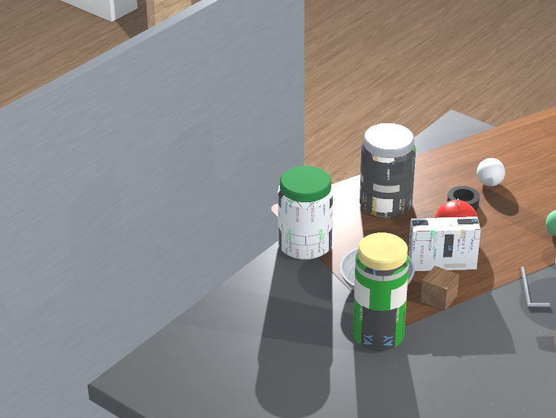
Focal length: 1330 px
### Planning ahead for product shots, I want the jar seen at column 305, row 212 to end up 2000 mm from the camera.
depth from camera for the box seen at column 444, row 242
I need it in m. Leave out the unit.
1.82

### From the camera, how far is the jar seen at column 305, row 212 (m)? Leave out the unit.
1.82

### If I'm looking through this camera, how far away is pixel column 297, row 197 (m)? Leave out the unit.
1.81

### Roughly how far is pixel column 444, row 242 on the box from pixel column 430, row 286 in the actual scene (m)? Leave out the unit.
0.08

